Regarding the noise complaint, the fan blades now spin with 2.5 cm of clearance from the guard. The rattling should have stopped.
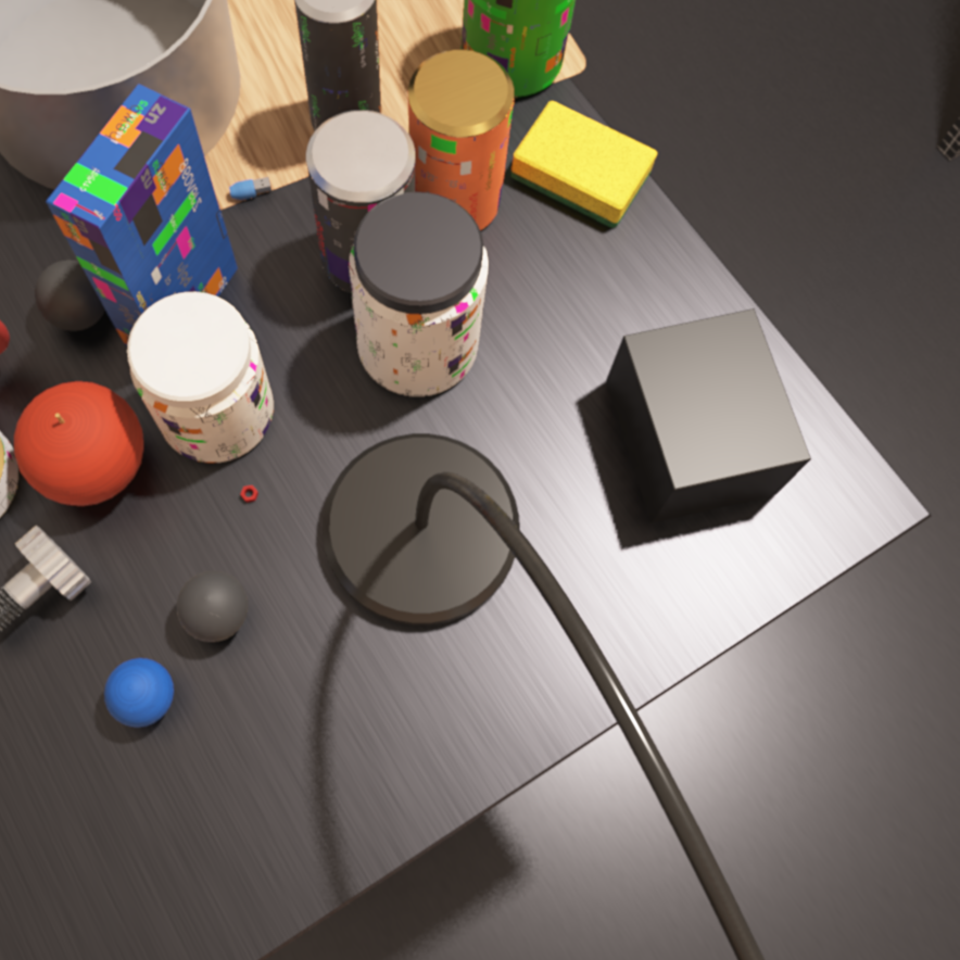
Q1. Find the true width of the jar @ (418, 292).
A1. I'd say 7.7 cm.

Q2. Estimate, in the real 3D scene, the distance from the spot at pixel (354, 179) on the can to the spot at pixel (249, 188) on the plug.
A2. approx 15.5 cm

